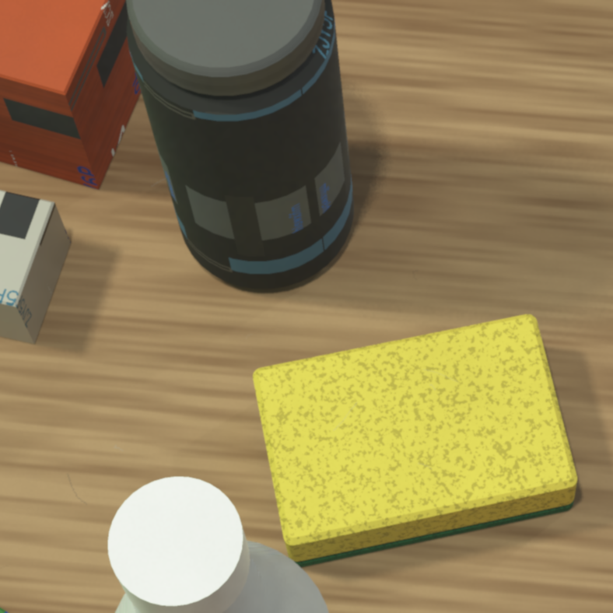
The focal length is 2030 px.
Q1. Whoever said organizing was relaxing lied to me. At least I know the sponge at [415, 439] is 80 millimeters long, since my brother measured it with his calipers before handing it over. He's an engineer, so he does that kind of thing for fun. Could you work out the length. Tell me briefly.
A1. Along its longest axis, the sponge at [415, 439] measures 80 millimeters.

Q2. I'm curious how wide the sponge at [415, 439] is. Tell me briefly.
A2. Measured across, the sponge at [415, 439] comes to 55 millimeters.

